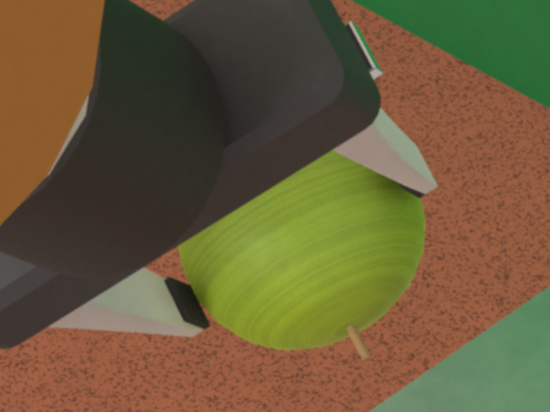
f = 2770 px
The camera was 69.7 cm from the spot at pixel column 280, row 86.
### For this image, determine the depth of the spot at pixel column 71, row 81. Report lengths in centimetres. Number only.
56.7

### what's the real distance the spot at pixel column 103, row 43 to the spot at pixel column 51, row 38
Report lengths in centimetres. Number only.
7.6

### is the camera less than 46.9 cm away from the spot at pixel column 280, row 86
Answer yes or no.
no

